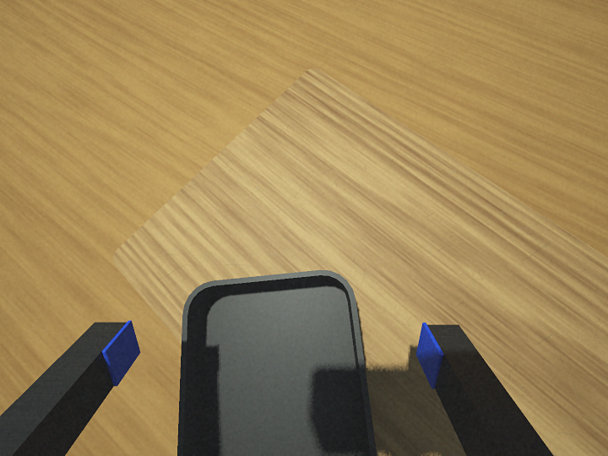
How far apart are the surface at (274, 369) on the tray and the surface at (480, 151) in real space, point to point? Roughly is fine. Approx. 8 inches
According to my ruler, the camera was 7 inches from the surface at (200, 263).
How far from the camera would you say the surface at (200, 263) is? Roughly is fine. 7 inches
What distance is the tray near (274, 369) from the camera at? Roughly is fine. Approx. 6 inches
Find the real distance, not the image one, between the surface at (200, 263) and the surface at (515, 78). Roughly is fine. Approx. 10 inches
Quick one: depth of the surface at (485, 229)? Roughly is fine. Approx. 7 inches
